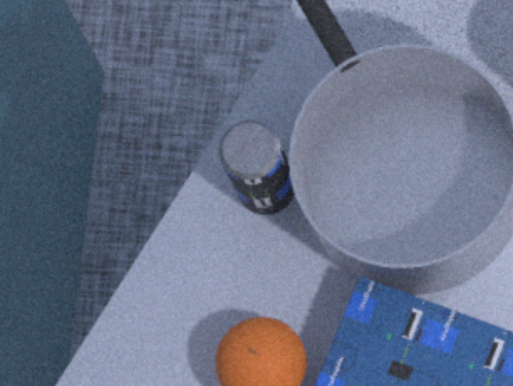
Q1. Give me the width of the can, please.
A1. 0.05 m

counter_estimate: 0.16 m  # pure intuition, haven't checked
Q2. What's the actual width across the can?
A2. 0.05 m

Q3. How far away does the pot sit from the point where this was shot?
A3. 3.69 m

